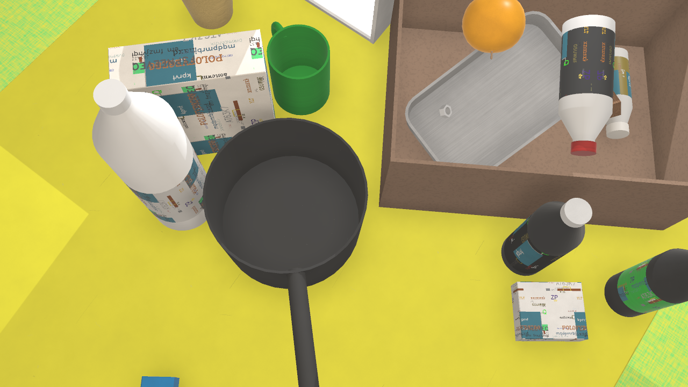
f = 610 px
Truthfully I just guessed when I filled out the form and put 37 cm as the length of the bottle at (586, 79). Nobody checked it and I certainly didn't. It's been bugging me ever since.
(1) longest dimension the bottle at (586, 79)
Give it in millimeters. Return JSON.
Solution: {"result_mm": 173}
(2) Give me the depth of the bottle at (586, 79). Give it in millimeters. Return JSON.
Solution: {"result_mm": 743}
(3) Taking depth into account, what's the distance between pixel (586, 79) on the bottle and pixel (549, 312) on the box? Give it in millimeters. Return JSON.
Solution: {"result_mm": 296}
